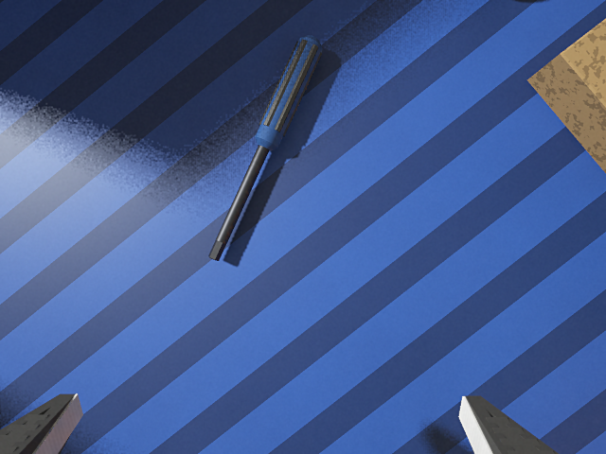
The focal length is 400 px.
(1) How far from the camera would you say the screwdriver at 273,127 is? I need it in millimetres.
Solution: Approx. 203 mm
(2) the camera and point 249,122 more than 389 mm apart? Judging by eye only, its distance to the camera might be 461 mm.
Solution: Nope
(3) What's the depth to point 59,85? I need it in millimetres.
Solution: Approx. 225 mm
